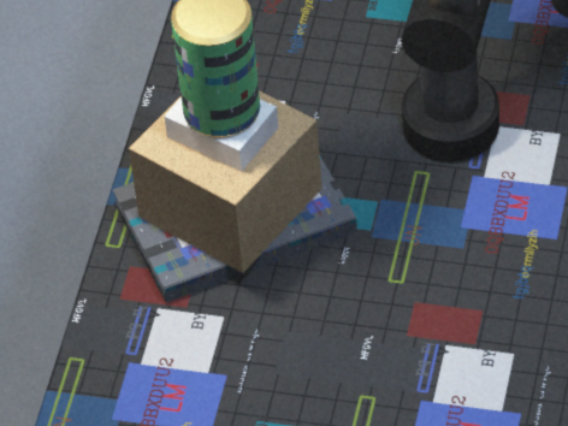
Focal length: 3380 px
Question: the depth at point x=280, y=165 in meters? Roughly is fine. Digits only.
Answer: 2.9

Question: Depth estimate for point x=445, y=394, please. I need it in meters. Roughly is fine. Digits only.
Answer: 2.9

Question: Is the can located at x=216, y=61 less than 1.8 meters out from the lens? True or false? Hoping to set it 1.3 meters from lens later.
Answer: false

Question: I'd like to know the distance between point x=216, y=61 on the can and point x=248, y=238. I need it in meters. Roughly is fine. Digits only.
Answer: 0.2

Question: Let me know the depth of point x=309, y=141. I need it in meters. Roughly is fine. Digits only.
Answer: 2.9

